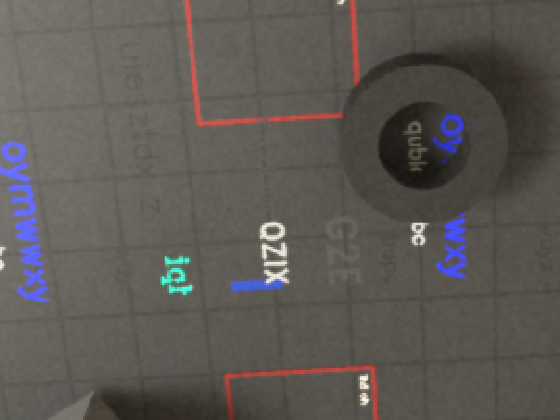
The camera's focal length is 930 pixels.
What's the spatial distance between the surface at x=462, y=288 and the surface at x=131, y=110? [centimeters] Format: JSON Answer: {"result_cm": 14.2}
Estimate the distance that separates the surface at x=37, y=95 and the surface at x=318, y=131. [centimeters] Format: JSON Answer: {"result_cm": 10.3}
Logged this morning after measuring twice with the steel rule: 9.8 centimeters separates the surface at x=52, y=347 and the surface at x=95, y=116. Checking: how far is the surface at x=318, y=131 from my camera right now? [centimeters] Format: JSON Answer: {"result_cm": 34}
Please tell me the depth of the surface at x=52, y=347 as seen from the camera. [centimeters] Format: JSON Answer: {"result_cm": 37.8}
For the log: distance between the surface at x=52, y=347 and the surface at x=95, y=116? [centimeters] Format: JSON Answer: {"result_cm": 9.8}
